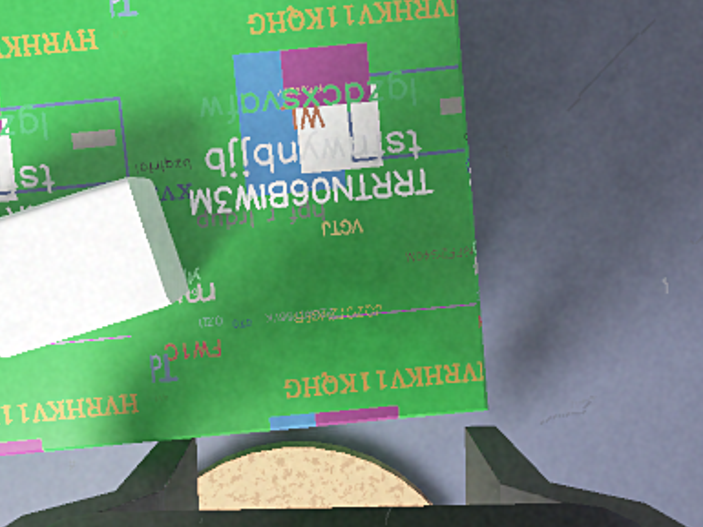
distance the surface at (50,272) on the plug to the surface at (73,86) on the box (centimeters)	3.5
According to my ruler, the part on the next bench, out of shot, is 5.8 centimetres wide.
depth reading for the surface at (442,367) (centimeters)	11.3
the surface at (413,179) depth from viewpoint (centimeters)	10.9
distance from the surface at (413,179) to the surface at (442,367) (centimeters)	3.5
